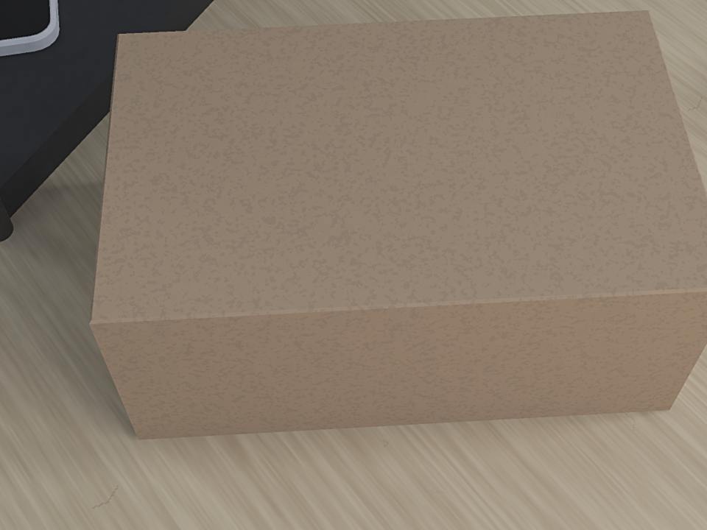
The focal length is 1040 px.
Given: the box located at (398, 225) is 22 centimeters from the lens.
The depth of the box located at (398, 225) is 22 centimeters.
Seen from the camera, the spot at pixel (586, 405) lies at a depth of 25 centimeters.
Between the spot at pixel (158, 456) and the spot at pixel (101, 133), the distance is 11 centimeters.
